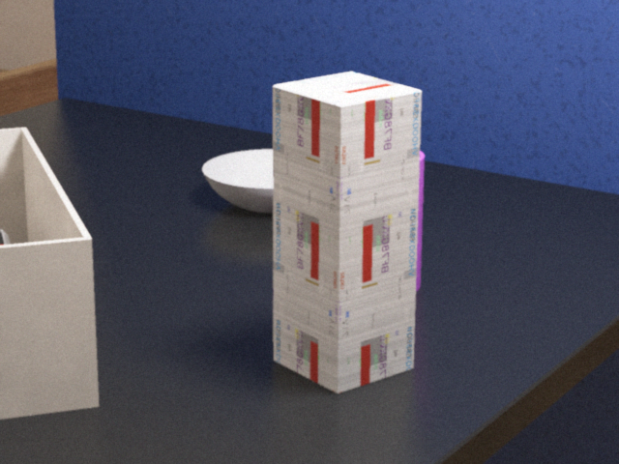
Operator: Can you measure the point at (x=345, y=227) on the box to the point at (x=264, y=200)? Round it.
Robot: about 39 cm
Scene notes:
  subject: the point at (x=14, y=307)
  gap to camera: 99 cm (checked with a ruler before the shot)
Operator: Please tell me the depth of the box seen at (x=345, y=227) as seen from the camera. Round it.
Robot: about 101 cm
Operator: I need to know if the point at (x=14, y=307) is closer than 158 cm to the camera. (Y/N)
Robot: Y
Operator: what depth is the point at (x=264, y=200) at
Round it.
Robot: about 140 cm
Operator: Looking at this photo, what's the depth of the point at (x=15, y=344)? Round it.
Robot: about 100 cm
